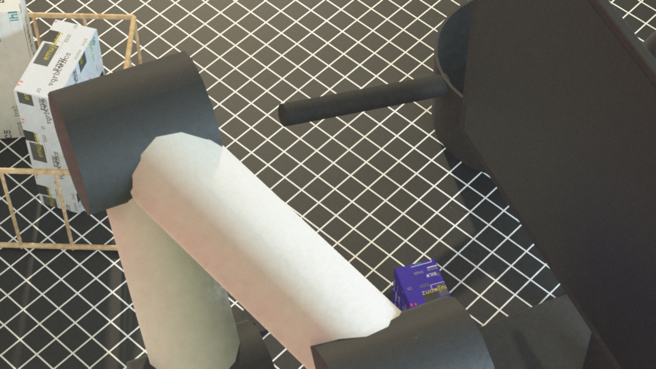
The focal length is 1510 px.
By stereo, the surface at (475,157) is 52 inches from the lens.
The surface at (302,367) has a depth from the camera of 47.6 inches.
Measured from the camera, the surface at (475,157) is 52 inches away.
